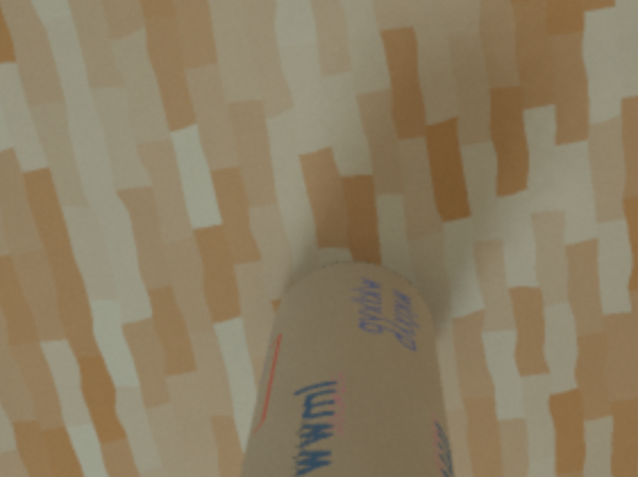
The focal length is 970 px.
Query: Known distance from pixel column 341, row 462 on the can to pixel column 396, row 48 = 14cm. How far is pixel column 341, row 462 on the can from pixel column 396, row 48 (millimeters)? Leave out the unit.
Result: 140
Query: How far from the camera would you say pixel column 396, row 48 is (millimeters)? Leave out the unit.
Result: 295
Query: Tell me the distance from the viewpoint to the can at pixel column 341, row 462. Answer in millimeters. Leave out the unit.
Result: 204
